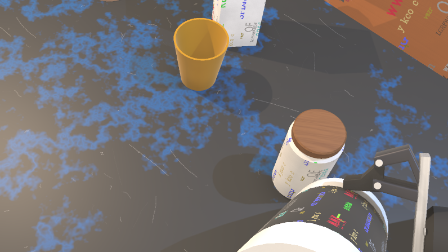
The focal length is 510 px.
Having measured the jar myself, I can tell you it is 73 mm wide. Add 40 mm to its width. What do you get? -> 113 mm.
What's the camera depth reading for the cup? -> Roughly 858 mm.
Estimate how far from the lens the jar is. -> Roughly 647 mm.
